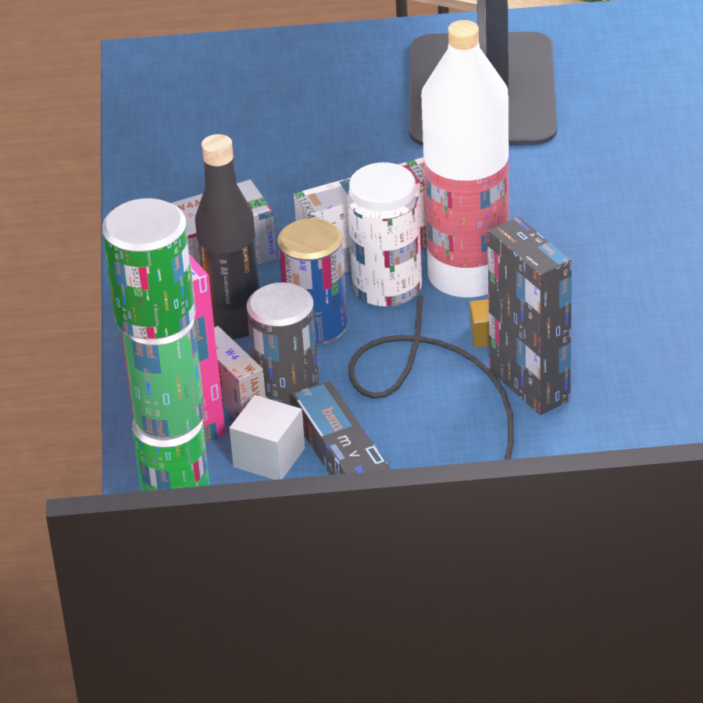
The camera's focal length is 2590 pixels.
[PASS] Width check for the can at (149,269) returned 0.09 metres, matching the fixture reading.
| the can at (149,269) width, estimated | 0.09 metres. |
